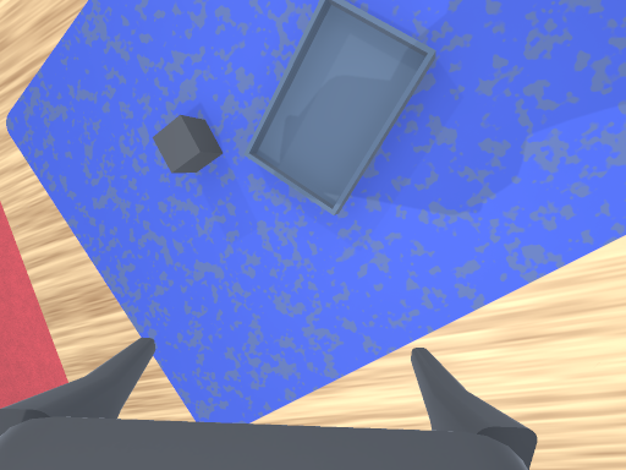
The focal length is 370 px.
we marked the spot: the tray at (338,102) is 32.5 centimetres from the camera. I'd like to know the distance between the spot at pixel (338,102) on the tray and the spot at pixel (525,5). 15.5 centimetres
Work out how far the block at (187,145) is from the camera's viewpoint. 34.1 centimetres
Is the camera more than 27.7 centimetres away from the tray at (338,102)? yes
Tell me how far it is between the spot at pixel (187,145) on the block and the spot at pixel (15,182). 30.7 centimetres
